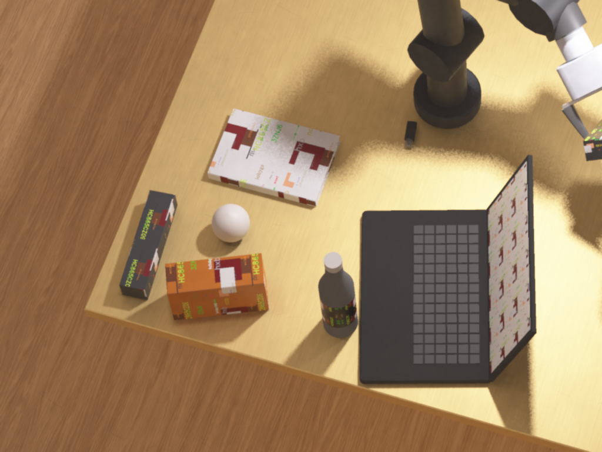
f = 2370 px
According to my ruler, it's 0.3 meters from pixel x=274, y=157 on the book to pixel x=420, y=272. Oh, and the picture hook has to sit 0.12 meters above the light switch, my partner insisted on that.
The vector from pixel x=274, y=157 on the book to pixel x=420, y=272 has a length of 0.3 meters.
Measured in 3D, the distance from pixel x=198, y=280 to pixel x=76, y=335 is 0.8 meters.
